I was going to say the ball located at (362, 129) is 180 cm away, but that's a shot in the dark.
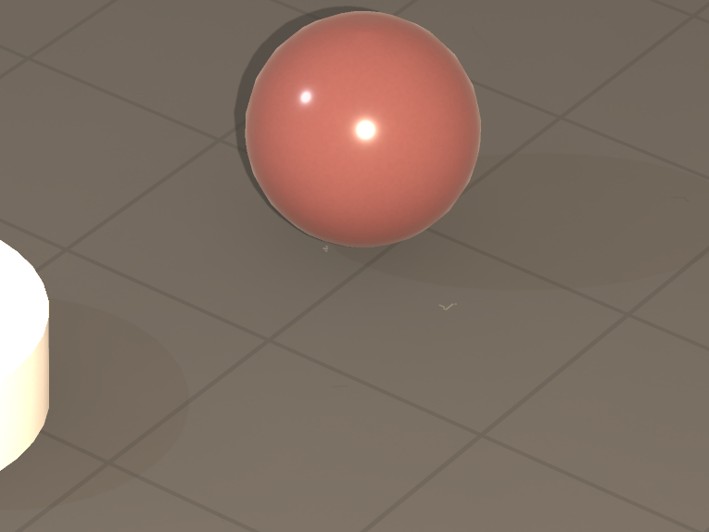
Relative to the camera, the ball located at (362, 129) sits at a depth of 95.8 cm.
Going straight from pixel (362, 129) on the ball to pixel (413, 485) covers 7 cm.
